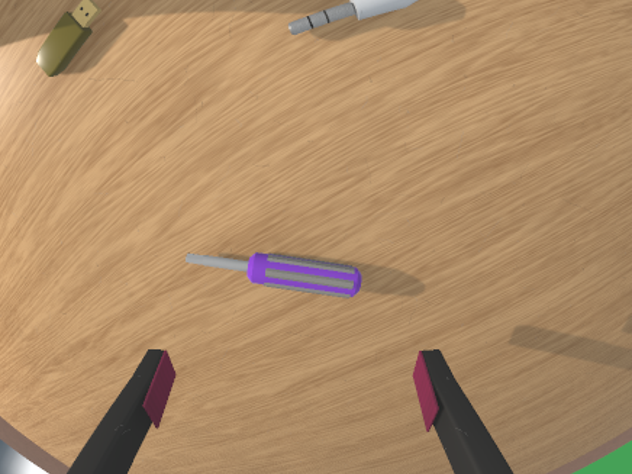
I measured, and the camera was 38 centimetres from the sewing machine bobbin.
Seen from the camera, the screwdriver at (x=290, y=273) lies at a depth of 18.5 centimetres.
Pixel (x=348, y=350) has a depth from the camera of 23.4 centimetres.
